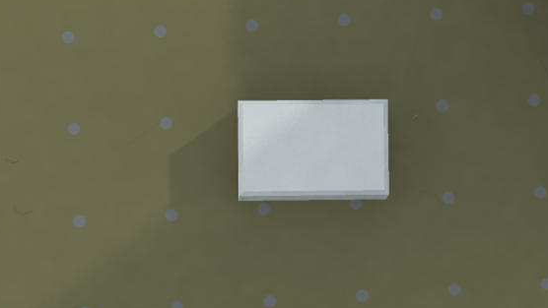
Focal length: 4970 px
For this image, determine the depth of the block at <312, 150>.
4.5 ft
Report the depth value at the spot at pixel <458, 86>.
4.6 ft
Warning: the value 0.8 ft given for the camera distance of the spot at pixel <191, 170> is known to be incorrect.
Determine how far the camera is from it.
4.6 ft
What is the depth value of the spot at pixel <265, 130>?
4.5 ft
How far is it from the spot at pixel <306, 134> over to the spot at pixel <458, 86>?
0.2 ft
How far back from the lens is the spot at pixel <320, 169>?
4.5 ft
